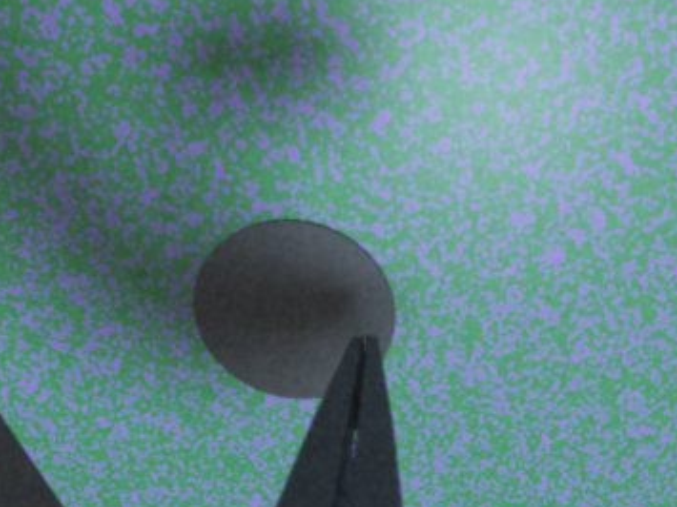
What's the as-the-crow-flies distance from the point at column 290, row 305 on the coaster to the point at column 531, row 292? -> 11.6 centimeters
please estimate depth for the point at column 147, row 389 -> 25.5 centimeters
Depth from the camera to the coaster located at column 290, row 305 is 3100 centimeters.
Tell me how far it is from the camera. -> Roughly 22.3 centimeters. The 3100 centimeters figure must have the wrong number or unit.
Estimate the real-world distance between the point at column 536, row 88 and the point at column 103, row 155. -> 18.2 centimeters
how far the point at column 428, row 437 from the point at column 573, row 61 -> 19.7 centimeters
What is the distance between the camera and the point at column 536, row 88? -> 18 centimeters
